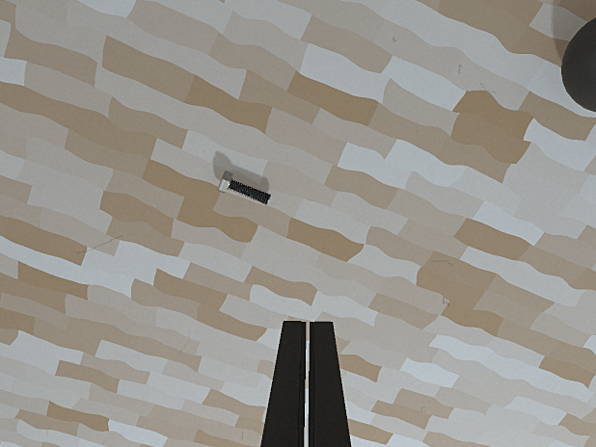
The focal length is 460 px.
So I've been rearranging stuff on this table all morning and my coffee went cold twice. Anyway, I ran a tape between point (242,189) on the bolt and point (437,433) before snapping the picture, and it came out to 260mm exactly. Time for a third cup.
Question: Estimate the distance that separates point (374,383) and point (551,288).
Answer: 145mm

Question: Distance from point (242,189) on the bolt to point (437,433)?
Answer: It comes to 260mm.

